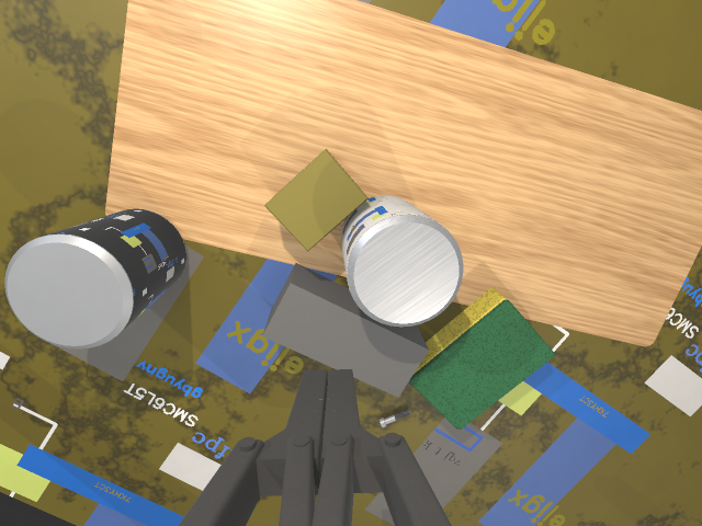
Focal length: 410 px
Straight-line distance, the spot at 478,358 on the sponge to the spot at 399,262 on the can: 15.7 centimetres.
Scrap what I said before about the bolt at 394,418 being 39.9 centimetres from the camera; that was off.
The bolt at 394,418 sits 40.5 centimetres from the camera.
